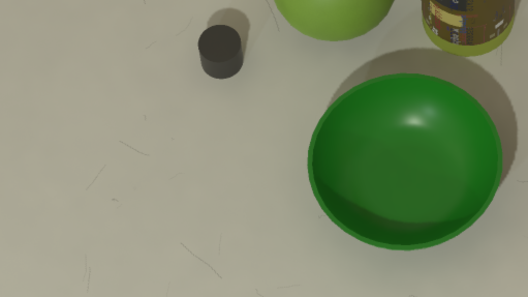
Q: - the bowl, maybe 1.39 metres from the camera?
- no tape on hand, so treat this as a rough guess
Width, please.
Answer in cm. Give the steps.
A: Distance from the camera ≈ 167.0 cm
Edge pixels: (307, 161), (502, 161)
Size in the image = 502 − 307 = 195 px
Focal length ≈ 2750 px
Actual size = distance from the camera × size in the image / focal length = 167.0 × 195 / 2750 = 11.8 cm
